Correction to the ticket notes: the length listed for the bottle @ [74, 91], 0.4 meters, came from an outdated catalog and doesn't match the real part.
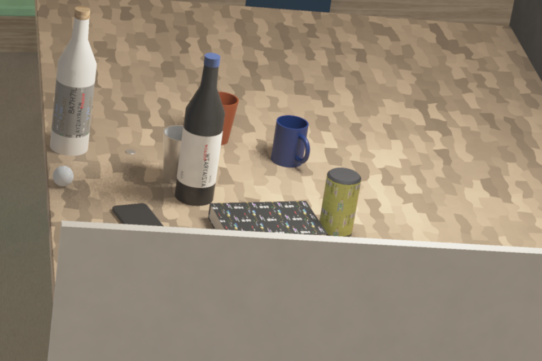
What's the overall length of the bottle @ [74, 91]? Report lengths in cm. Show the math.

Depth ≈ 404.2 cm
Opposite edges: (68, 155), (82, 6)
Size in the image = √((82 - 68)² + (155 - 6)²) = 150 px
Focal length ≈ 2060 px
Actual size = depth × size in the image / focal length = 404.2 × 150 / 2060 = 29.4 cm
